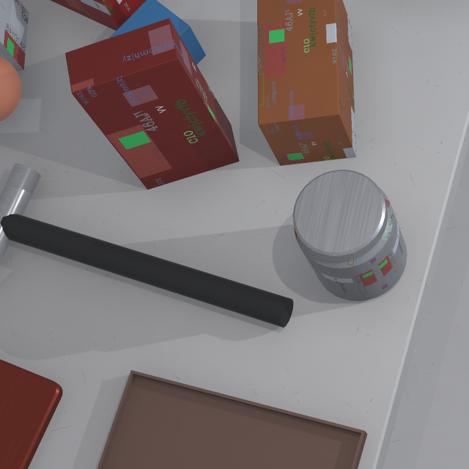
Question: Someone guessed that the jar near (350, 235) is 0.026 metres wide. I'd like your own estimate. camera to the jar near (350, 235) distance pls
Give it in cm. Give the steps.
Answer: Real size ~ 7.4 cm
Edges: (306, 257), (393, 213)
Apparent size = sqrt((393 - 306)**2 + (257 - 213)**2) = 97 px
Focal length ~ 1260 px
Distance from the camera = focal length * real size / apparent size = 1260 * 7.4 / 97 = 96.1 cm
